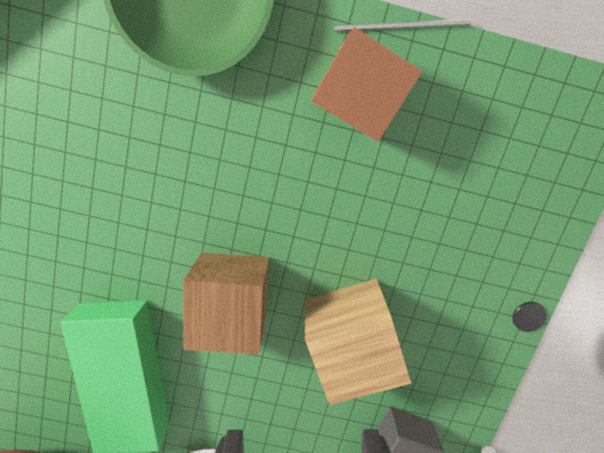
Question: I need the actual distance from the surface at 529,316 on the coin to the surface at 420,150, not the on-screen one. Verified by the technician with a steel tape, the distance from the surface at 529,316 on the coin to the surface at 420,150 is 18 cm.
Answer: 18 cm

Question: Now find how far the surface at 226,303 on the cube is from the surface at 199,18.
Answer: 20.6 cm

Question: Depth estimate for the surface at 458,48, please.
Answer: 31.4 cm

